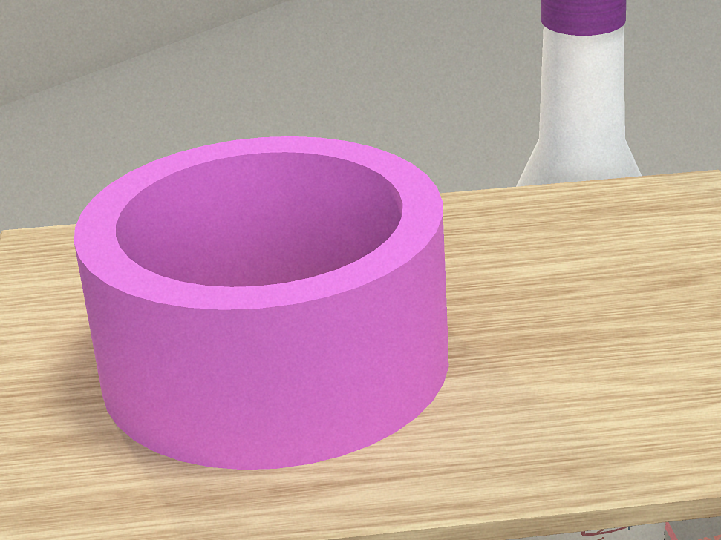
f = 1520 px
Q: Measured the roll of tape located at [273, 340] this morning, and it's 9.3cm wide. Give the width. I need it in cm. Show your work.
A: Physical span ≈ 9.3 cm (your figure)
Answer: 9.3 cm
